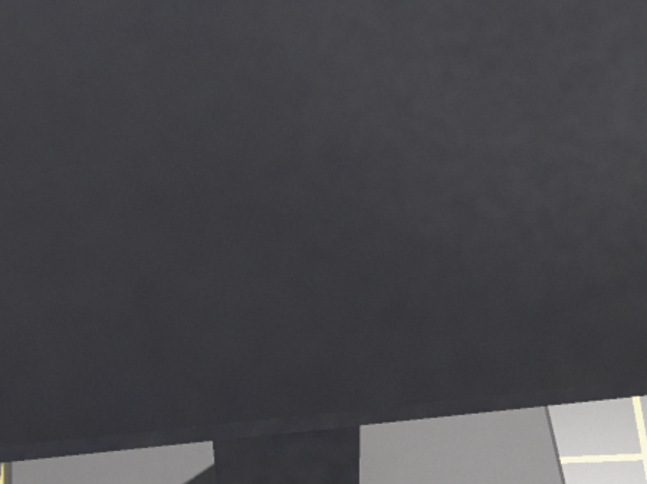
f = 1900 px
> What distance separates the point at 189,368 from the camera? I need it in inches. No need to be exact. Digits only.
25
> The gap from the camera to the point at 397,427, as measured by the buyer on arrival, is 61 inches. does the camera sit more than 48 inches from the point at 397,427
Yes.
